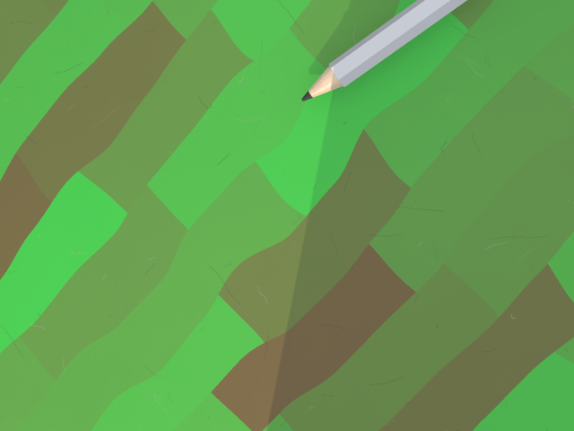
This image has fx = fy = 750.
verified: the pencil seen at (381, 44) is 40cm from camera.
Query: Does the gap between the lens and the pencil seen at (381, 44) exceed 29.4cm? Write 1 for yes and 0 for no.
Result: 1
